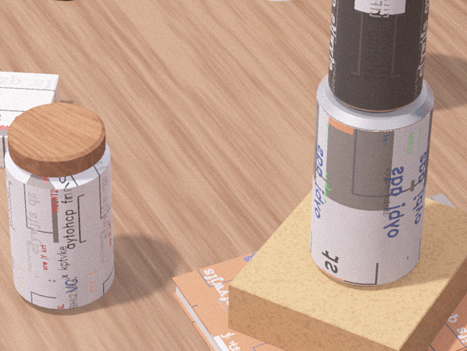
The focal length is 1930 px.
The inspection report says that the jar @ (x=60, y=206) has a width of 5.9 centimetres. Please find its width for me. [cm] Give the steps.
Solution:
Real size ≈ 5.9 cm, as given
So the width is 5.9 cm.
